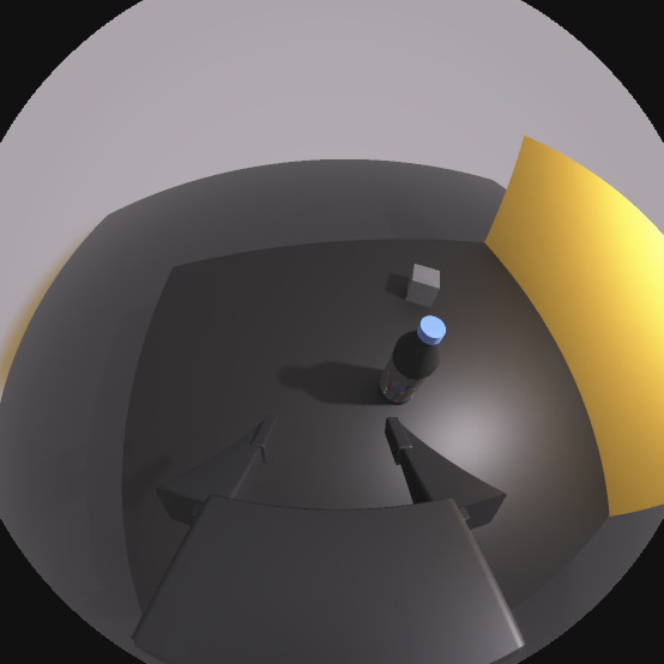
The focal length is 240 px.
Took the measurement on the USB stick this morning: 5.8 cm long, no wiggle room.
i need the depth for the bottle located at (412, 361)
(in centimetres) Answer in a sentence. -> The range from the camera to the bottle located at (412, 361) is 26.1 cm.
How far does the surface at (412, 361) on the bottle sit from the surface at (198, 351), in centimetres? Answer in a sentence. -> The segment joining the surface at (412, 361) on the bottle and the surface at (198, 351) has a length of 38.8 cm.
